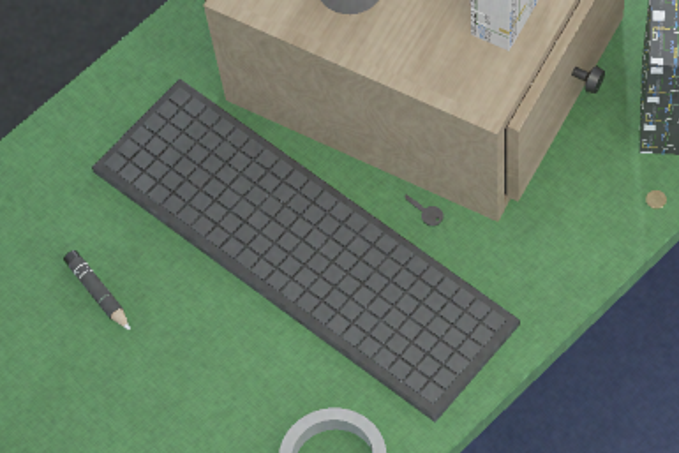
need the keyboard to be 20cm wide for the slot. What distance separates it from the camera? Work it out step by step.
Physical size ≈ 13.0 cm
Opposite edges: (266, 299), (342, 195)
Apparent size = √((342 − 266)² + (299 − 195)²) = 129 px
Focal length ≈ 2080 px
Depth = focal length × physical size / apparent size = 2080 × 13.0 / 129 = 209.6 cm
